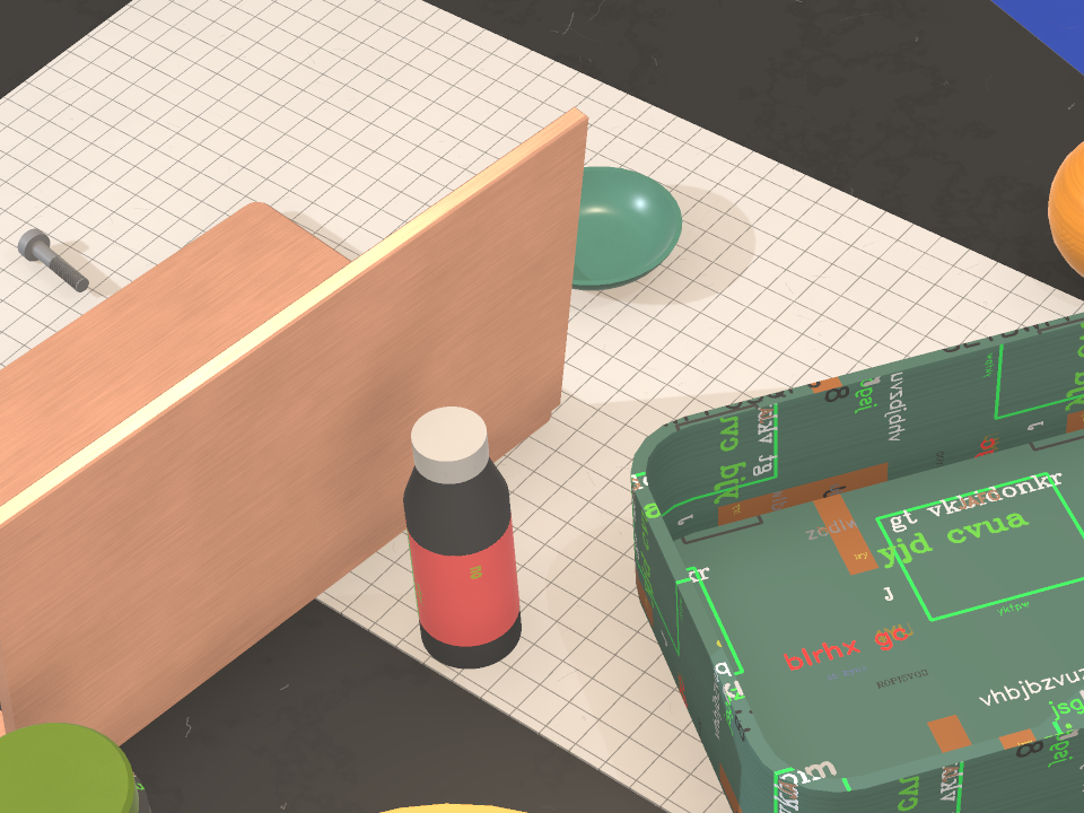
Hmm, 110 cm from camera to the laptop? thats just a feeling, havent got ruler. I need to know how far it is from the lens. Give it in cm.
around 110.9 cm
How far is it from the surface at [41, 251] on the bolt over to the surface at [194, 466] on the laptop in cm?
around 33.3 cm
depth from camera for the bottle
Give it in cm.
around 116.4 cm
